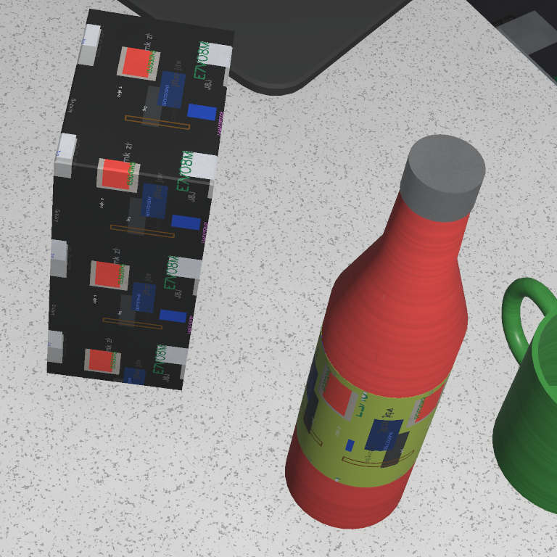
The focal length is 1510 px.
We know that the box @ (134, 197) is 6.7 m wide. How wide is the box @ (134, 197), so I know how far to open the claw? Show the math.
6.7 m can't be right, so I'll go by the picture.
Distance from the camera ~ 64.8 cm
Edge pixels: (53, 188), (209, 211)
Size in the image = sqrt((209 - 53)**2 + (211 - 188)**2) = 158 px
Actual size = distance from the camera * size in the image / focal length = 64.8 * 158 / 1510 = 6.8 cm
